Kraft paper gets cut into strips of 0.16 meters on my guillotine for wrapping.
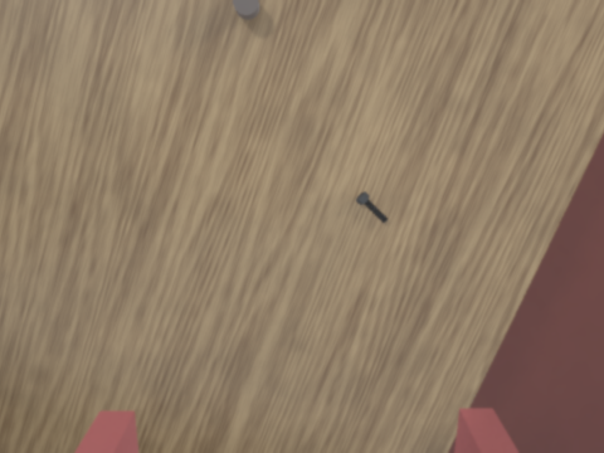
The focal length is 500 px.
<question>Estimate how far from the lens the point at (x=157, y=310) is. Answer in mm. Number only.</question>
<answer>421</answer>
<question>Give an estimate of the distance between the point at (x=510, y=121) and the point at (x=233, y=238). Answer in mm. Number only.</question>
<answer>241</answer>
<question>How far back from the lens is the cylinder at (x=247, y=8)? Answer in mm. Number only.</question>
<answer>347</answer>
